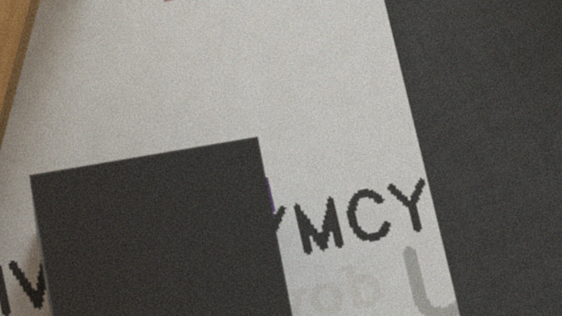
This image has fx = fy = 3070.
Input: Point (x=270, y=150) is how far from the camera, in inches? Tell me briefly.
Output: The distance between the lens and point (x=270, y=150) is 20.4in.
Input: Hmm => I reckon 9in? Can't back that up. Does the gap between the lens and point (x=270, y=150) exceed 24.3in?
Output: Nope.
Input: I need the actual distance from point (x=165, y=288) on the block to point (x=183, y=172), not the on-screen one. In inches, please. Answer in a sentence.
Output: The direct distance between point (x=165, y=288) on the block and point (x=183, y=172) works out to 0.7in.
